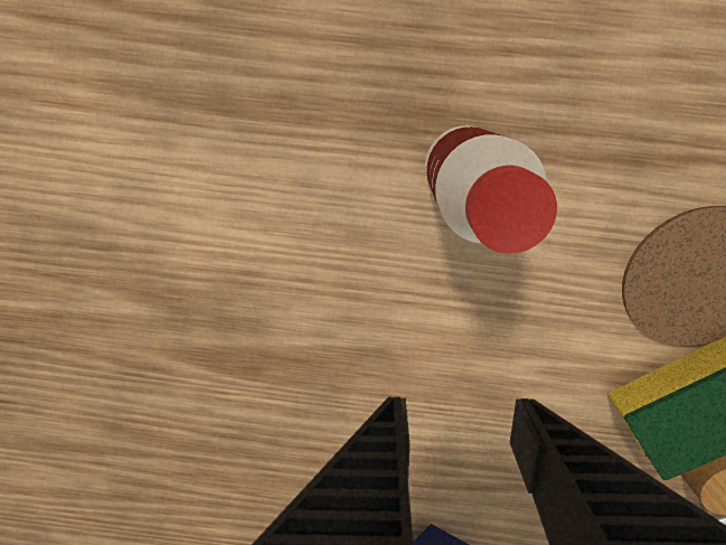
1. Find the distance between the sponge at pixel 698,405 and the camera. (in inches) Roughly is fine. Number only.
12
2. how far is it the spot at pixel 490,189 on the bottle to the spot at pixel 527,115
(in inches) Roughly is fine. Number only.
5
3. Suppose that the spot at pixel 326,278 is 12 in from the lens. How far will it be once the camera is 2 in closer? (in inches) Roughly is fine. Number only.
10
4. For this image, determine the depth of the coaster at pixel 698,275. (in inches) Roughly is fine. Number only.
11
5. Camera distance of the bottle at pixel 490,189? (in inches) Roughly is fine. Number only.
6
